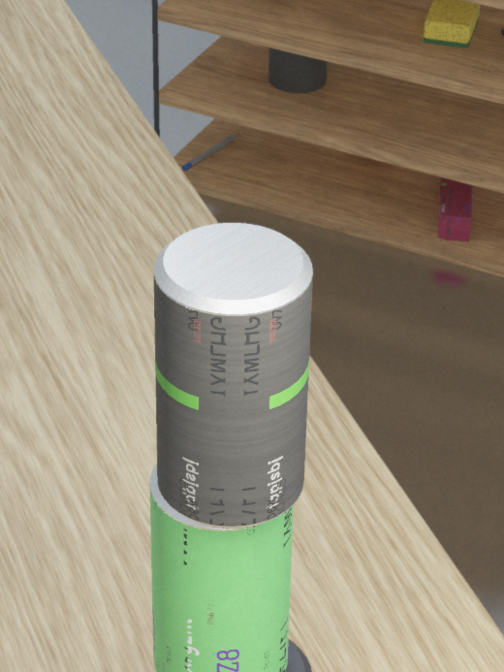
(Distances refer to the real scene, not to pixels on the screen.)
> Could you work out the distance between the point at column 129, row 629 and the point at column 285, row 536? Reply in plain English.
That's roughly 31.7 cm.
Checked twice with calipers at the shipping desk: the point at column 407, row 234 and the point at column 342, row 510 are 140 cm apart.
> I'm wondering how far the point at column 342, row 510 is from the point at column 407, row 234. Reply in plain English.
Straight line: 140 cm.
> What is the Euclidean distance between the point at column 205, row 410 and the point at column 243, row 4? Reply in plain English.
Straight line: 187.1 cm.
